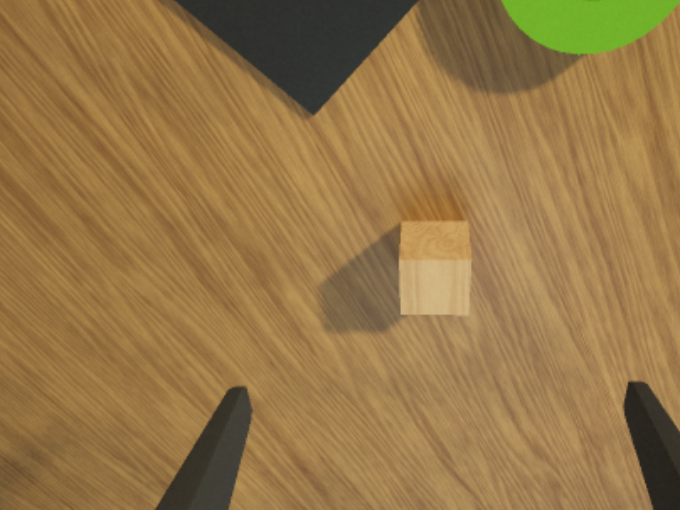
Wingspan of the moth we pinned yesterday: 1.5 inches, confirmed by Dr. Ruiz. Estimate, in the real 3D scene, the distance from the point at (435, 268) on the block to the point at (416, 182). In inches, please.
About 1.6 inches.
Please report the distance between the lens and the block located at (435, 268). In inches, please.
About 9.8 inches.
